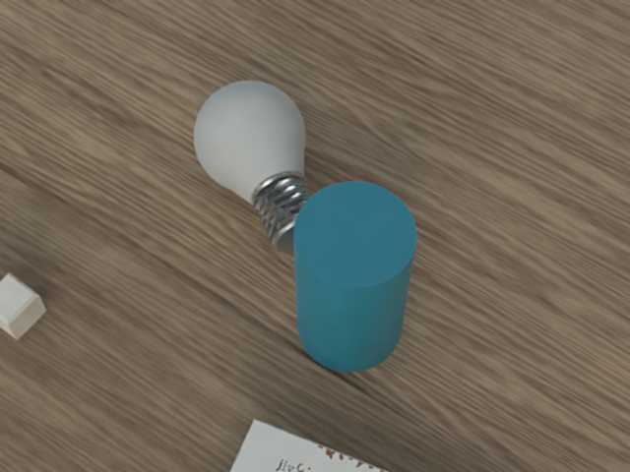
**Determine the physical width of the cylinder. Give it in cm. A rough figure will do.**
4

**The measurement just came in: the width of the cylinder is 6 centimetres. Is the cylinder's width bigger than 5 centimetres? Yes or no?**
yes

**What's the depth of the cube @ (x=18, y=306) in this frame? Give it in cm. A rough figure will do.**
63

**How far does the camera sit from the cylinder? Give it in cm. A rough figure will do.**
55

